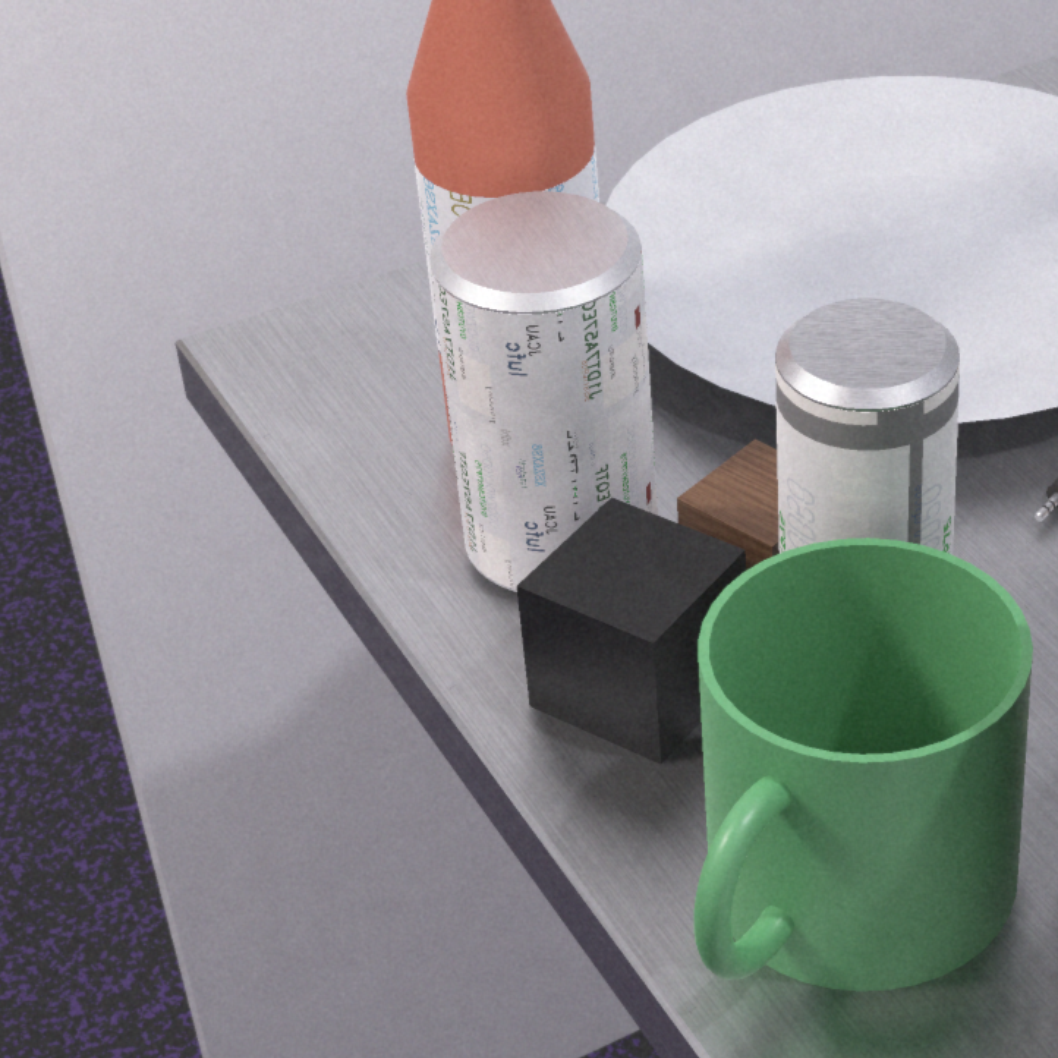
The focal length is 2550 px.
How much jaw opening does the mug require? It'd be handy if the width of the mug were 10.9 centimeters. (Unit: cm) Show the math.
Depth ≈ 69.8 cm
Edges: (703, 761), (1024, 766)
Apparent size = √((1024 - 703)² + (766 - 761)²) = 321 px
True size = depth × apparent size / focal length = 69.8 × 321 / 2550 = 8.8 cm
